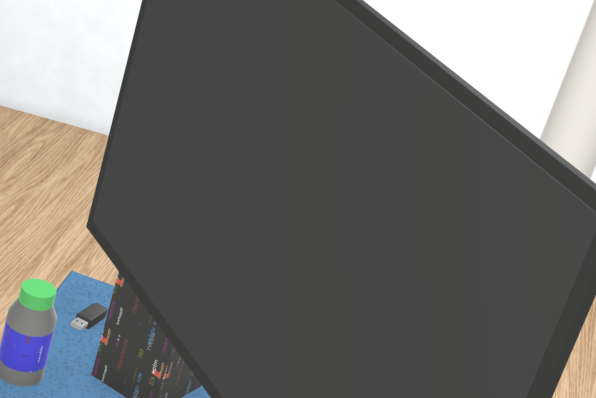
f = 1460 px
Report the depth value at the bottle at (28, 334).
Around 1.234 m.

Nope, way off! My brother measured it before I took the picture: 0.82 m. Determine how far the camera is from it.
Based on your figure, 0.82 m.

